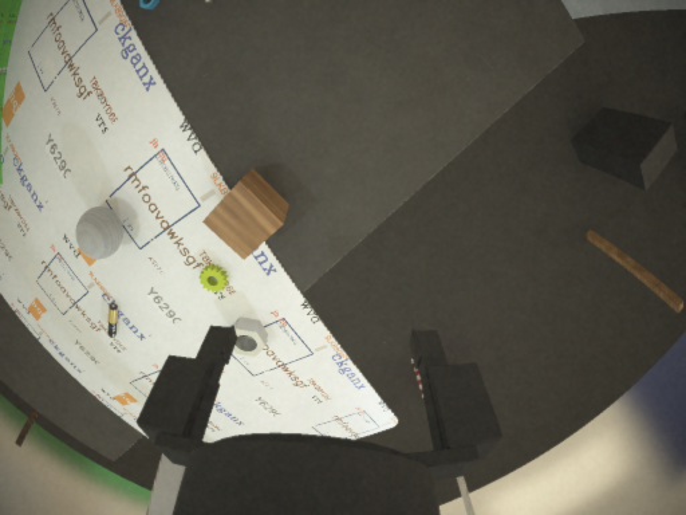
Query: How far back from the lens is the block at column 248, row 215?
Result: 7.3 inches
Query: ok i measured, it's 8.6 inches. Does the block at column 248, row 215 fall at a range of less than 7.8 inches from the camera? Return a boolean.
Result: false
